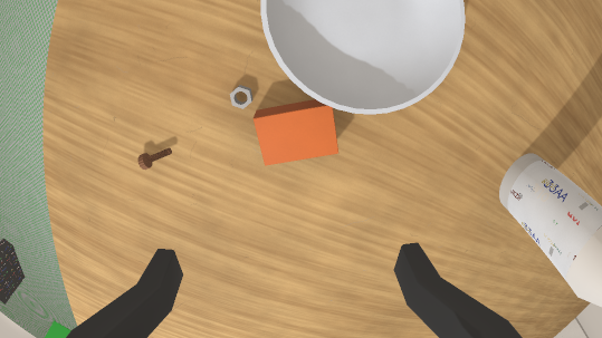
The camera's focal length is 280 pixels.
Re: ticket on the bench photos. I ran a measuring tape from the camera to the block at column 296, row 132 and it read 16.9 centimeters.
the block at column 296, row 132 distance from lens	16.9 centimeters
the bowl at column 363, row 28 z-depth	15.4 centimeters
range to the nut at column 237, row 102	17.3 centimeters
